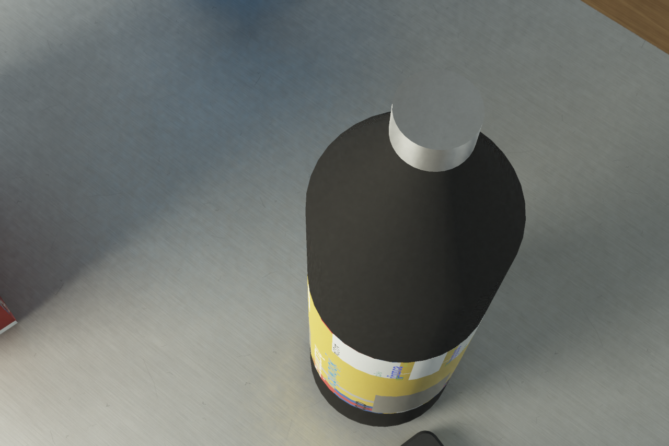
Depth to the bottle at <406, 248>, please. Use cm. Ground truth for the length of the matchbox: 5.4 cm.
34.5 cm.
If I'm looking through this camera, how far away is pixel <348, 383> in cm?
50 cm.
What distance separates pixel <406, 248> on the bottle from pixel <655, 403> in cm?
31.3 cm.
